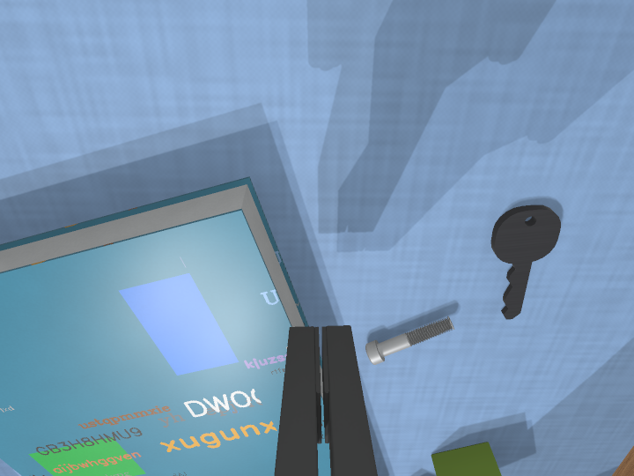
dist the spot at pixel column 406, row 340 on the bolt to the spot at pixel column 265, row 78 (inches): 4.5
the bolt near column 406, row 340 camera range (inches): 6.8
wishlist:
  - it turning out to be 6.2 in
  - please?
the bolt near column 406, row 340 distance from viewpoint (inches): 6.8
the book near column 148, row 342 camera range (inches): 5.8
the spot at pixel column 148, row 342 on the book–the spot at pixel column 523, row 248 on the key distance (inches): 5.4
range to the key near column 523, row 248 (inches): 6.1
